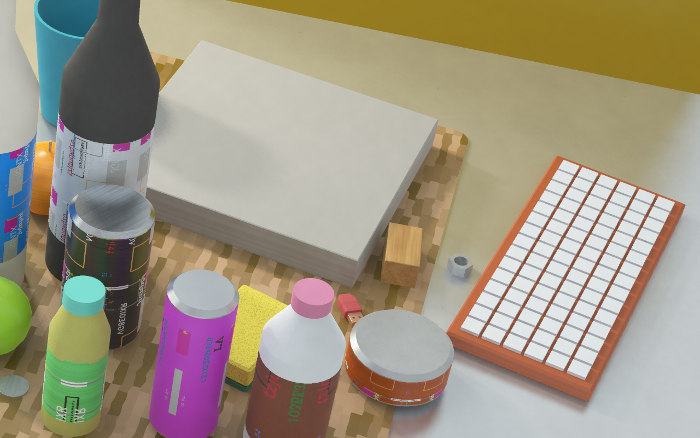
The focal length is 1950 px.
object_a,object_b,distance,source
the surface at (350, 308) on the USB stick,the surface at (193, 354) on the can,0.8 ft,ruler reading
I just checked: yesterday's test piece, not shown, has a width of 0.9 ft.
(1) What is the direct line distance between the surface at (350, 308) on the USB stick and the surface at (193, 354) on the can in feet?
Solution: 0.8 ft
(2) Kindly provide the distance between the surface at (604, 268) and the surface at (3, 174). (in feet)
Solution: 1.9 ft
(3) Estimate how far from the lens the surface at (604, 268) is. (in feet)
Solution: 5.9 ft
